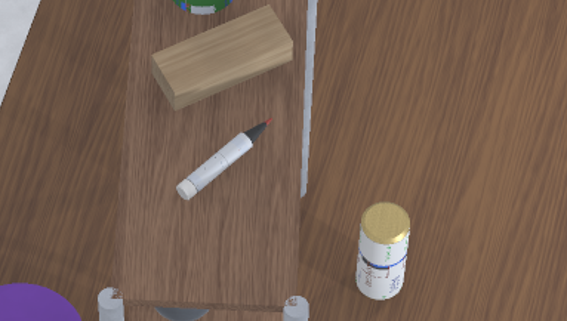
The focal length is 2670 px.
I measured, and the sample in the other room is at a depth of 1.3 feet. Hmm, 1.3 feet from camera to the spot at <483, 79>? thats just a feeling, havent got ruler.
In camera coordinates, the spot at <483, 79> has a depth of 10.3 feet.
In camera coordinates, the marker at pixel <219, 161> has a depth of 7.9 feet.
